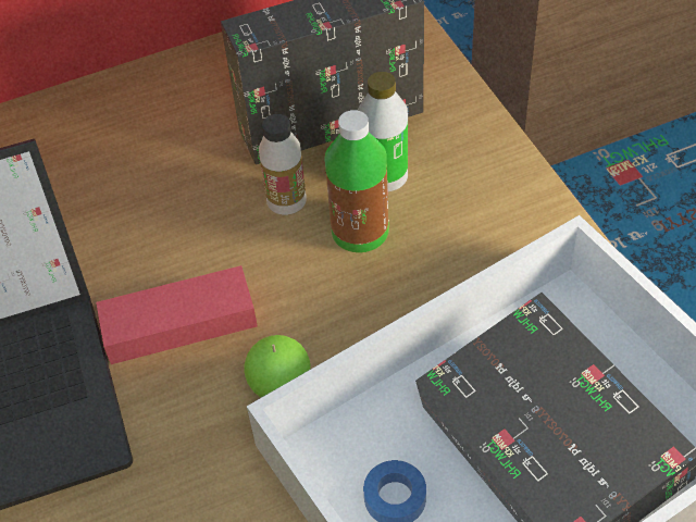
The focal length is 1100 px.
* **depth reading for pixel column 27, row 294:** 116 cm
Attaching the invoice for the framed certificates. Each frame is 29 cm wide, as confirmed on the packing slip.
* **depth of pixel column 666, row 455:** 96 cm
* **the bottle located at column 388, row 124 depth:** 119 cm
